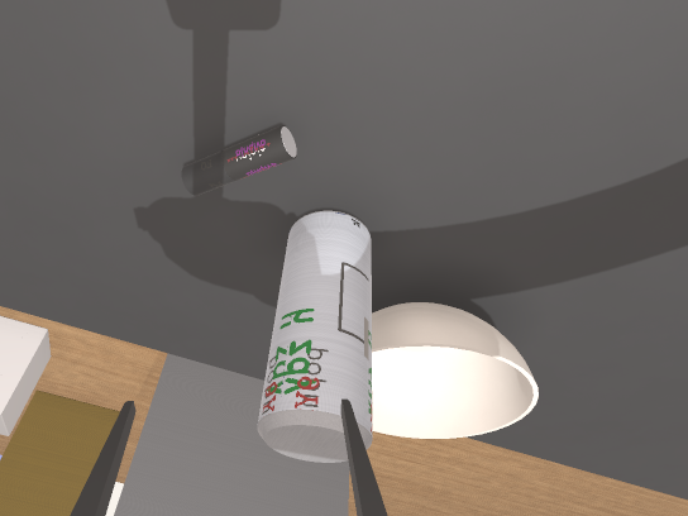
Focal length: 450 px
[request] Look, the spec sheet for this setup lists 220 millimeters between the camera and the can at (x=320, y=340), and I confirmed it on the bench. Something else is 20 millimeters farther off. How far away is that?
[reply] 240 millimeters
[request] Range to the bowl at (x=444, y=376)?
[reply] 402 millimeters
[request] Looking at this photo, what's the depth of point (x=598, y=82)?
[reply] 227 millimeters
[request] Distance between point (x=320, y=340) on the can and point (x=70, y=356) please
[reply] 2441 millimeters
